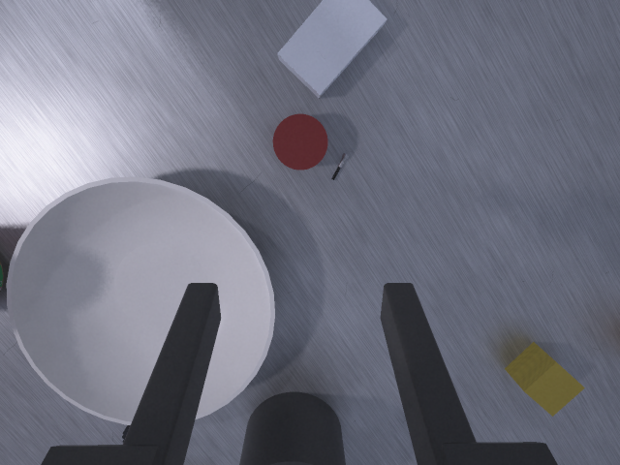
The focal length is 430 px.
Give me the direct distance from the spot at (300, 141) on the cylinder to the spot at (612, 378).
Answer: Somewhere around 32.2 cm.
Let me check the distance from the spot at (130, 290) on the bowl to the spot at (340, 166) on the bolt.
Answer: Somewhere around 18.5 cm.
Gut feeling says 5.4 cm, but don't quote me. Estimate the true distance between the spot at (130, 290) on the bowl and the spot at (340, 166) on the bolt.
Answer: Close to 18.5 cm.
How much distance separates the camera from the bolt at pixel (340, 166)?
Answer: 30.9 cm or so.
